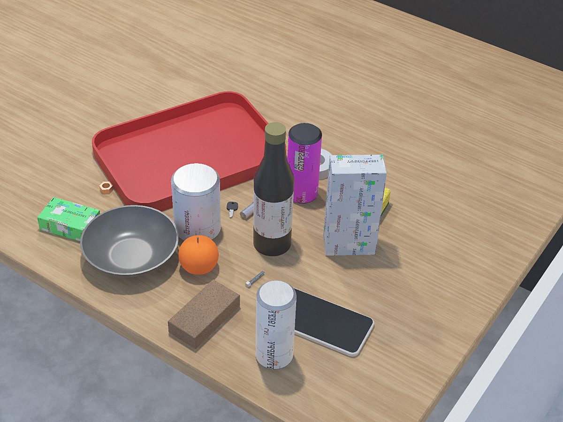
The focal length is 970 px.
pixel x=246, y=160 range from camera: 167 cm
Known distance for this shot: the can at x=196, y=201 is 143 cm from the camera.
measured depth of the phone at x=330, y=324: 138 cm
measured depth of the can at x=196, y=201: 143 cm
